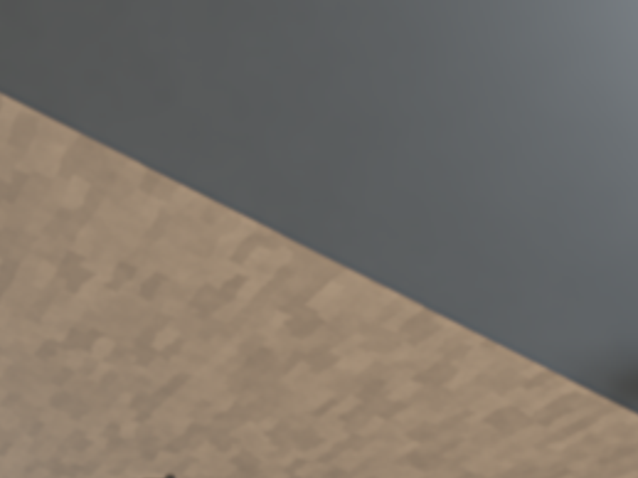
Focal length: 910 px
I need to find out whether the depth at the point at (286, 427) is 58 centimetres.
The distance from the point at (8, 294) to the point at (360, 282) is 84.3 centimetres.
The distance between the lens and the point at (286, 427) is 248.2 centimetres.
